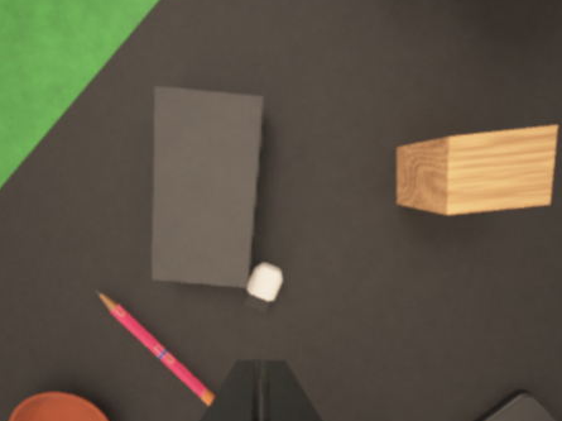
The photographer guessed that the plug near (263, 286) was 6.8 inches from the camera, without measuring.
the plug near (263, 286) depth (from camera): 8.6 inches.
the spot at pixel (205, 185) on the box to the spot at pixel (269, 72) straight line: 3.7 inches.
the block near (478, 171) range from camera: 6.7 inches.
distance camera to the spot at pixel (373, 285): 9.5 inches.
